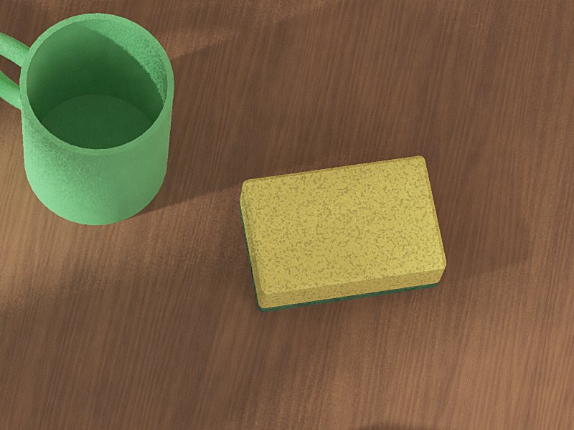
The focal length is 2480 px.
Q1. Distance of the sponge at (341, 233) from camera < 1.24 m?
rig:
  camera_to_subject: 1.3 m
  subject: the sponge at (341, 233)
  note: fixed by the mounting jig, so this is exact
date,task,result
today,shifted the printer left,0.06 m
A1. No.

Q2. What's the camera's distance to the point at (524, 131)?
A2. 1.37 m.

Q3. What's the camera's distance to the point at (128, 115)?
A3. 1.35 m.

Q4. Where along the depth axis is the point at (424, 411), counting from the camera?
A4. 1.31 m.

